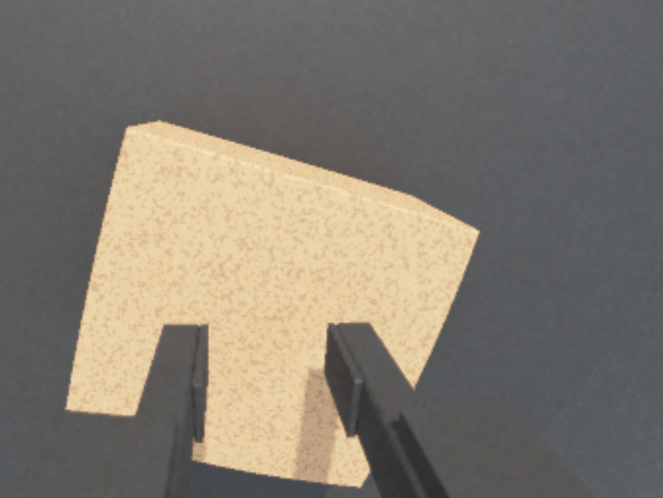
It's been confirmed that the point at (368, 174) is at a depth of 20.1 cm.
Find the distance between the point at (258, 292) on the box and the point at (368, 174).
Straight line: 8.5 cm.
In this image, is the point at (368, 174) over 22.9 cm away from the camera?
No
